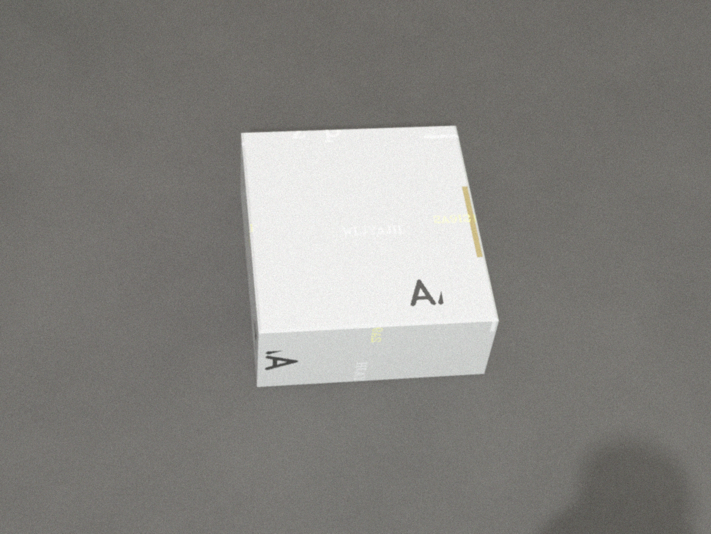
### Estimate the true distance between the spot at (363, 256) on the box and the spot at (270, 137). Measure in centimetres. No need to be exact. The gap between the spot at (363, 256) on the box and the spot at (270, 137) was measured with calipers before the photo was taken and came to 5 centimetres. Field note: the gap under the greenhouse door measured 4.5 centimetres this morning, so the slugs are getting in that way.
5 centimetres

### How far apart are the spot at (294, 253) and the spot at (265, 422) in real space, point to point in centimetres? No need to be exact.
5 centimetres

